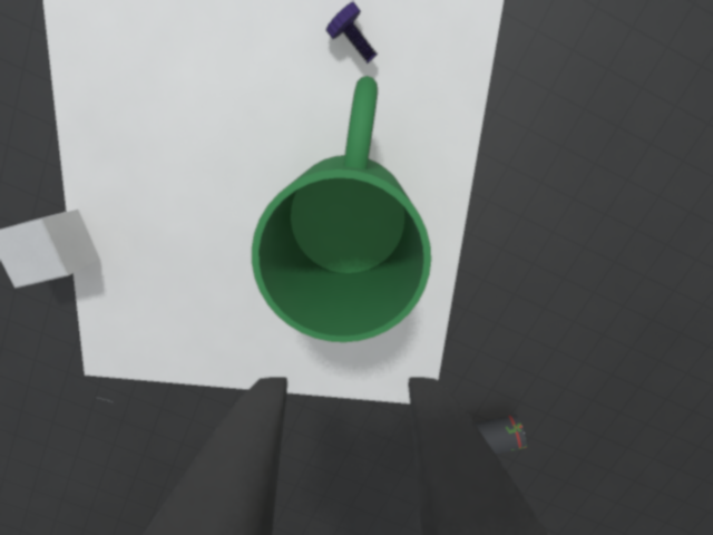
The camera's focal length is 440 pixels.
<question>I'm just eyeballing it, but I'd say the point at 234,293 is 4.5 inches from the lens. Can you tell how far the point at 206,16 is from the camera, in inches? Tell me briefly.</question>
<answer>Somewhere near 8.9 inches.</answer>
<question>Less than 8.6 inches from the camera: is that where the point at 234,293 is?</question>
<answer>No</answer>
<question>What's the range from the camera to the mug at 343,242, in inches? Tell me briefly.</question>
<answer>Maybe 10.2 inches.</answer>
